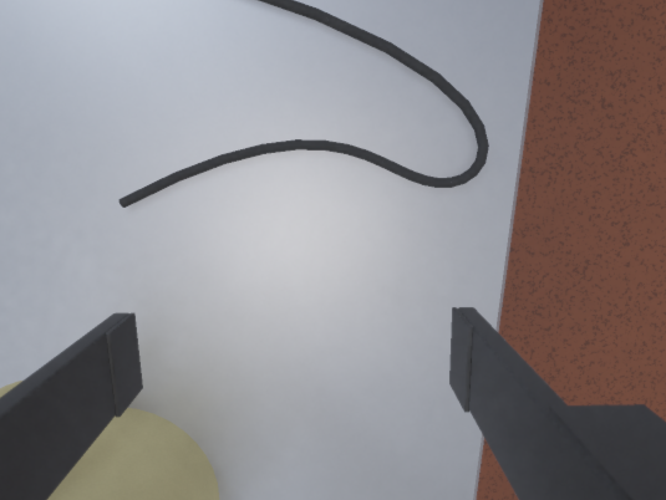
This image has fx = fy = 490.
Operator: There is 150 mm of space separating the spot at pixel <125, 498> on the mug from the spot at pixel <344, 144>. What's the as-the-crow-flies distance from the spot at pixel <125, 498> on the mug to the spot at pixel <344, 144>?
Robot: 150 mm
